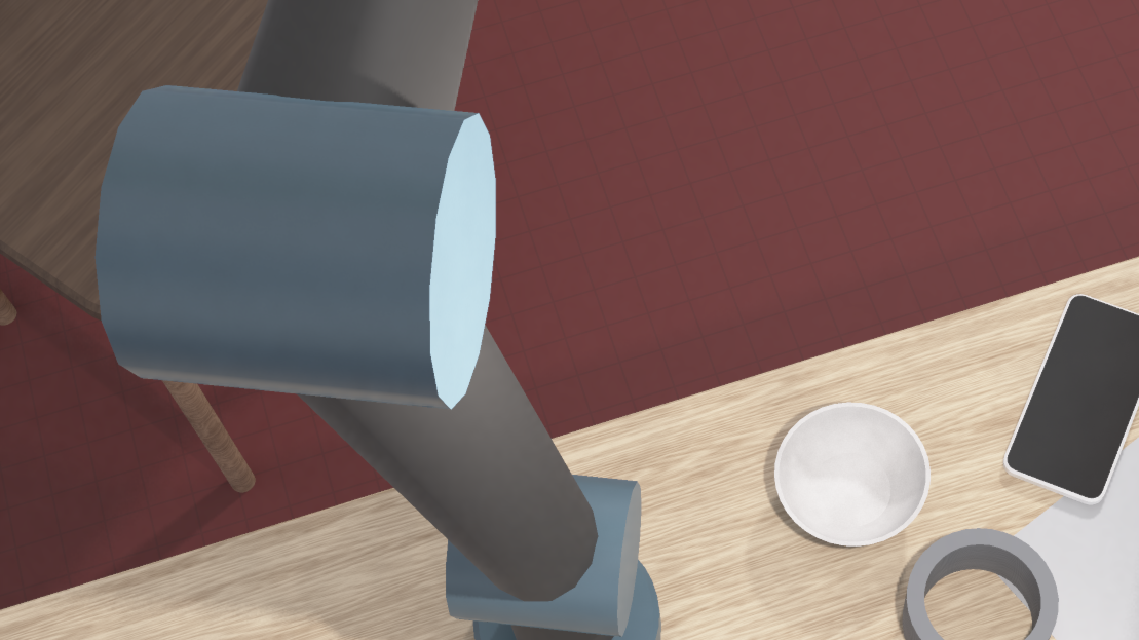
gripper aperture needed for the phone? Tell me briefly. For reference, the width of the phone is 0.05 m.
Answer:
0.05 m wide.
